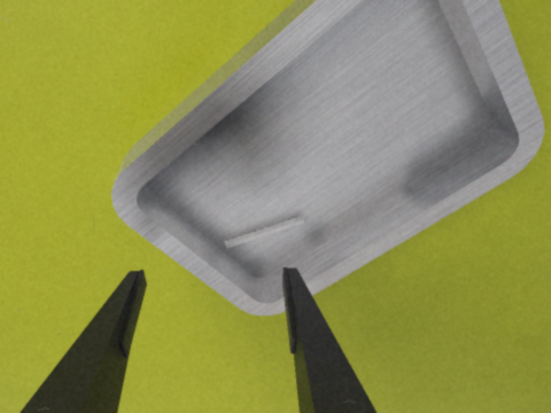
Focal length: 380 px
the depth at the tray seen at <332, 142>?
13 cm.
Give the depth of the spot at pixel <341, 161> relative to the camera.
13.4 cm.
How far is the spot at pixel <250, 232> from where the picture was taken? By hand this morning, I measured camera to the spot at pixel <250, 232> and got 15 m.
I think there's been a mix-up: it looks like 14.7 cm, not 15 m.
